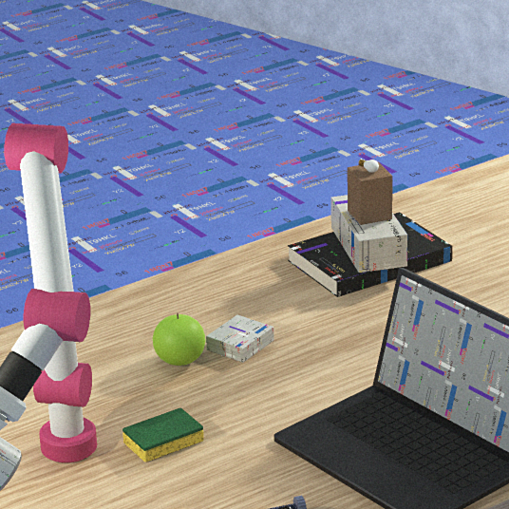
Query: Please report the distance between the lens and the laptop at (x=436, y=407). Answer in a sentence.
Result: The distance between the lens and the laptop at (x=436, y=407) is 9 feet.
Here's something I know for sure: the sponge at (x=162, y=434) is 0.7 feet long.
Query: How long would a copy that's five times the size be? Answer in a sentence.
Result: That comes to 3.5 feet.
